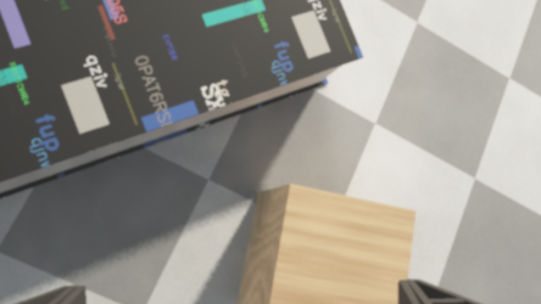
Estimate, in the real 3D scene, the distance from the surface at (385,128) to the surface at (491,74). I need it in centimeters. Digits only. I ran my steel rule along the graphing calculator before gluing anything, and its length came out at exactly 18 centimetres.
5.2

